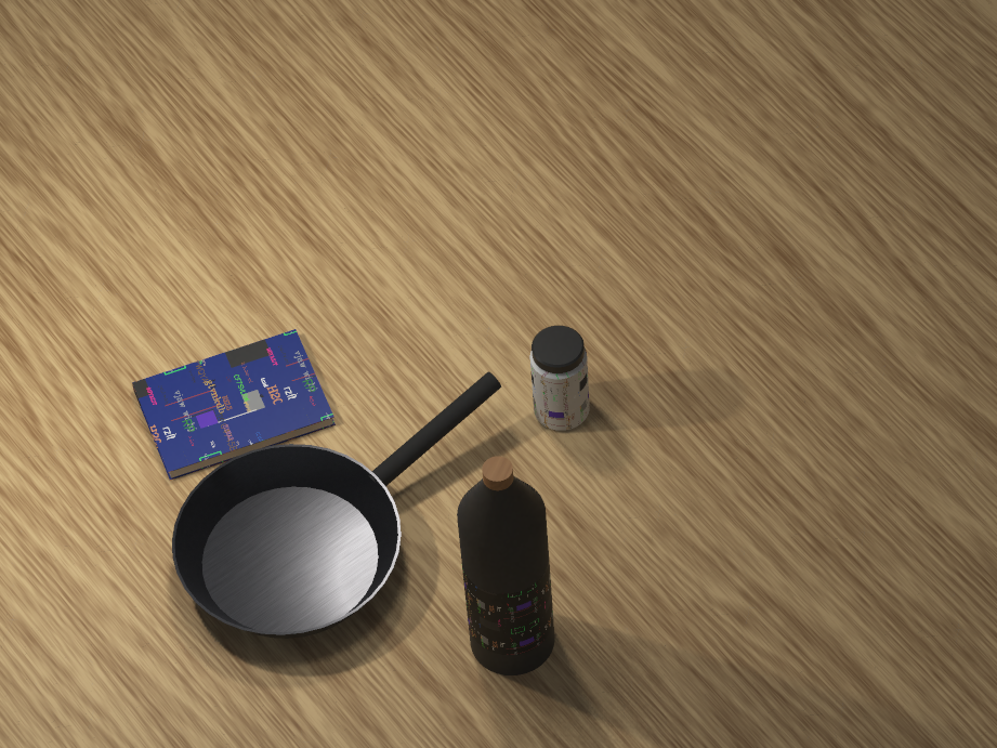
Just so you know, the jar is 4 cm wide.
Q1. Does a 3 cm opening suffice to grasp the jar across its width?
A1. No.

